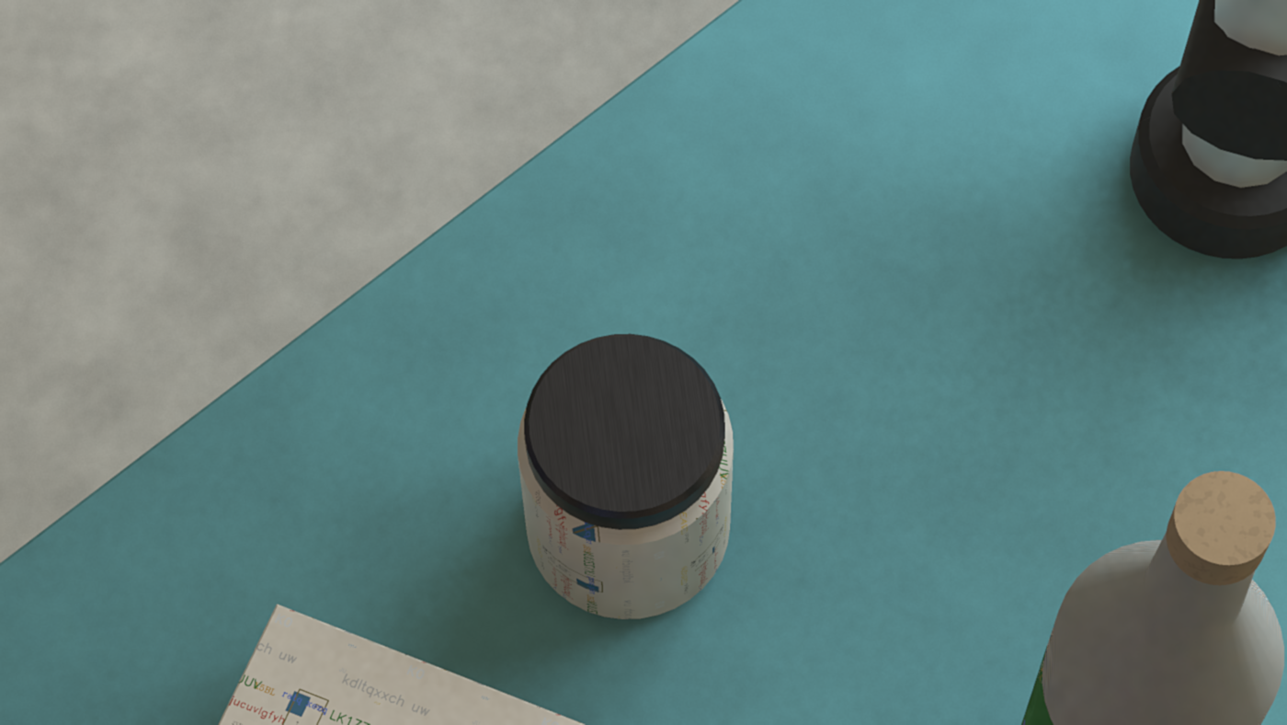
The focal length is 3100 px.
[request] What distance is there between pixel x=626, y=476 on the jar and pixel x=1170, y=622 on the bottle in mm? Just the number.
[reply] 246
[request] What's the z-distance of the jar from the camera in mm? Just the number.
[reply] 1138
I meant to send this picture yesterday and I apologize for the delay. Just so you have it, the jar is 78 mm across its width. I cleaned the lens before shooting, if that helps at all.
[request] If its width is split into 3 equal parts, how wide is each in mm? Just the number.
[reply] 26
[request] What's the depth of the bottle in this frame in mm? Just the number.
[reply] 958
